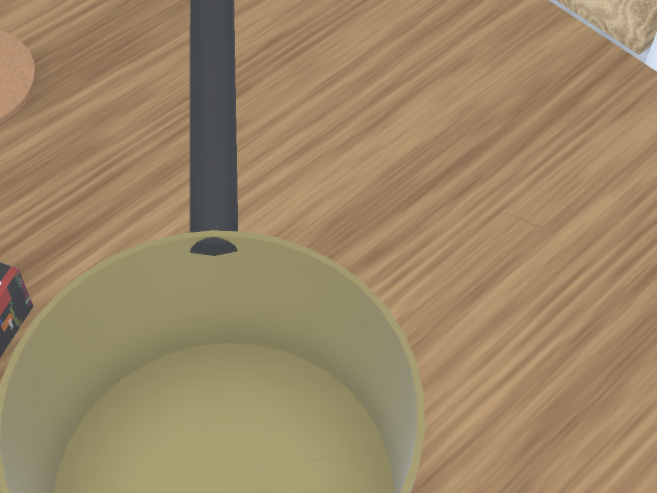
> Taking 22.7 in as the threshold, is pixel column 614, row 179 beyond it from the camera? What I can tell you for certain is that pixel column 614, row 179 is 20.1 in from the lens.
no
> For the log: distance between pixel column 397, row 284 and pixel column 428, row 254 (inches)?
approximately 0.9 in
